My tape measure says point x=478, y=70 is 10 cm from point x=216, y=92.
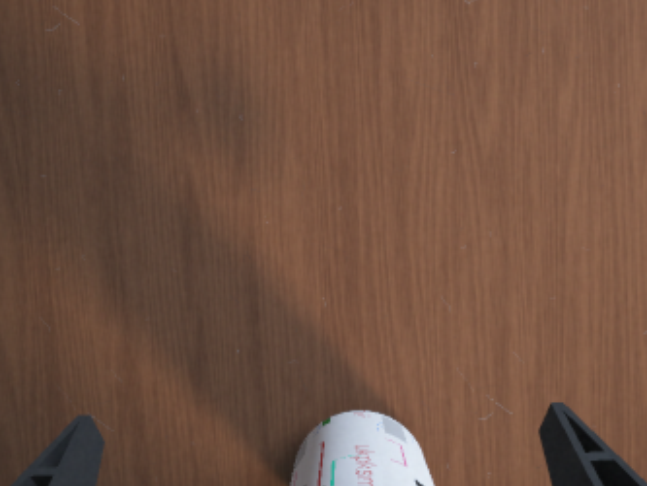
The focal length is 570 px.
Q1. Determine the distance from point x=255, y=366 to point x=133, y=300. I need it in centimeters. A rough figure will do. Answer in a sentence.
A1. The segment joining point x=255, y=366 and point x=133, y=300 has a length of 6 cm.

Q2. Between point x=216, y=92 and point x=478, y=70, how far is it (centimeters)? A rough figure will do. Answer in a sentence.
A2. From point x=478, y=70 to point x=216, y=92 it is 10 cm.

